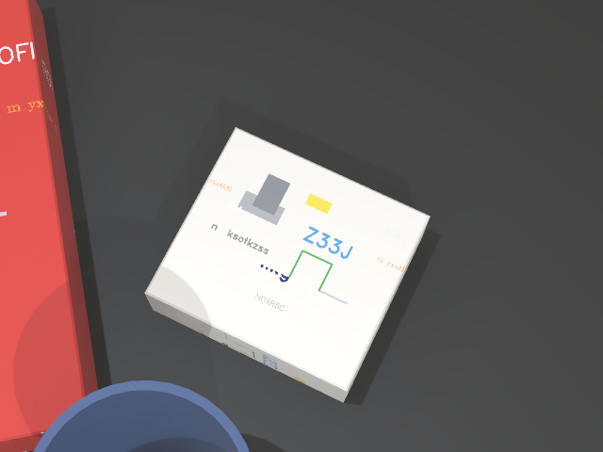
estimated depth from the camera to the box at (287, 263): 16.3 in.
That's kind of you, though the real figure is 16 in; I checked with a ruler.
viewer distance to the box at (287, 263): 16 in.
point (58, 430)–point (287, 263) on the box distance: 4.6 in.
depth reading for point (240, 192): 16.3 in.
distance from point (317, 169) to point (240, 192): 1.2 in.
